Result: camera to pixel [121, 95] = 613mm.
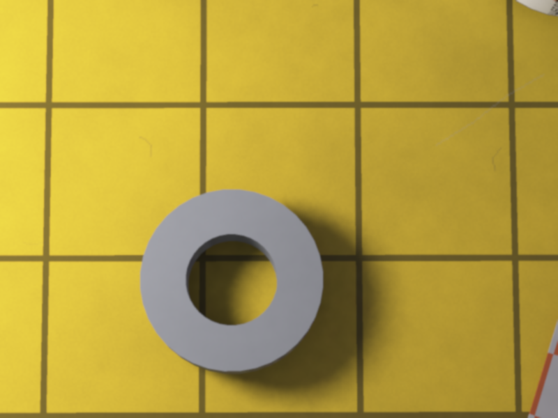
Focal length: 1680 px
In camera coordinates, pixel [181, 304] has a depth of 583mm.
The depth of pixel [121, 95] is 613mm.
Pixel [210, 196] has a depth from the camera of 589mm.
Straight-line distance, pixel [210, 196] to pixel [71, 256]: 57mm.
